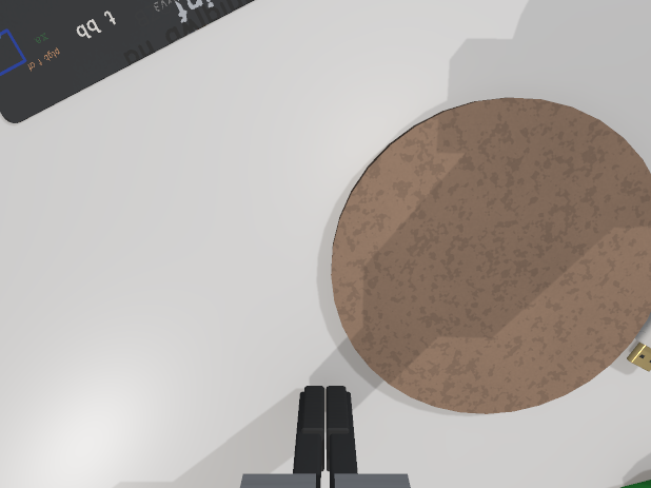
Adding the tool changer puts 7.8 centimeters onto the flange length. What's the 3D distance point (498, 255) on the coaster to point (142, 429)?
I'd say 13 centimeters.
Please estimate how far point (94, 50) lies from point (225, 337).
Somewhere around 9.1 centimeters.
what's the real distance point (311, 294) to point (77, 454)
approx 10.2 centimeters
